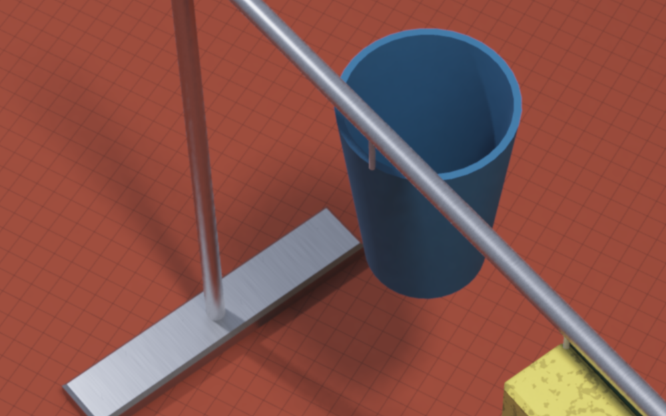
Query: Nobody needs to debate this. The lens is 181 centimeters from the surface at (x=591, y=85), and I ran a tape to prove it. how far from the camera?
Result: 181 centimeters
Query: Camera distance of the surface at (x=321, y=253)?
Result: 172.3 centimeters
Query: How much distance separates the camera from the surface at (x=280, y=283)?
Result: 171.1 centimeters
